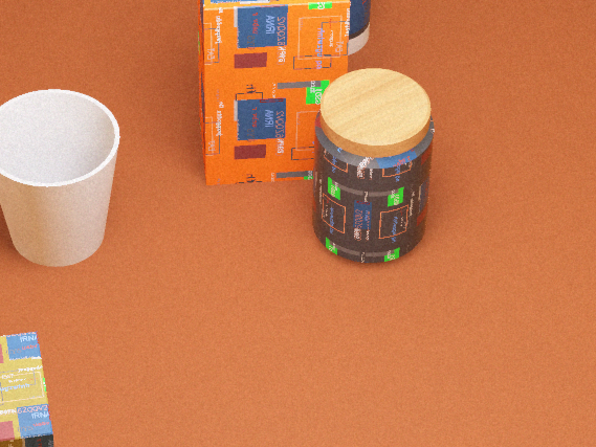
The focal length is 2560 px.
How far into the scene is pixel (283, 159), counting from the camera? 1.77 m
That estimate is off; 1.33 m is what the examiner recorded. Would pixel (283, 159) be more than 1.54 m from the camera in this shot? no
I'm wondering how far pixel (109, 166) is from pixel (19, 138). 0.06 m
